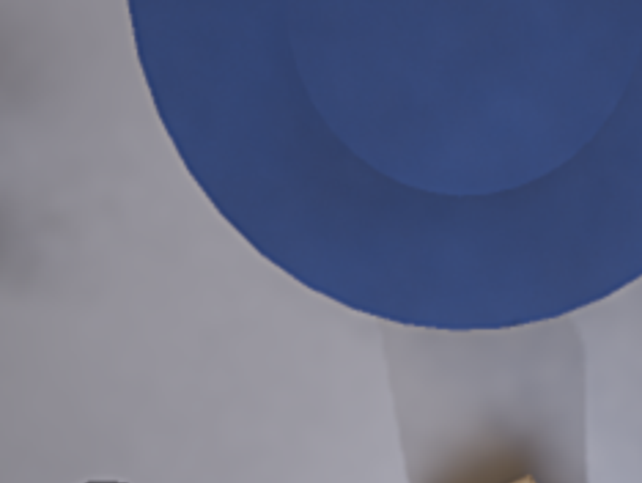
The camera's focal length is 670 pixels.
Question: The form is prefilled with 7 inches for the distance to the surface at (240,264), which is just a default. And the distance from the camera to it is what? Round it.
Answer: 8 inches

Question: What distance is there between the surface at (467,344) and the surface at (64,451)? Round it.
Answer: 5 inches

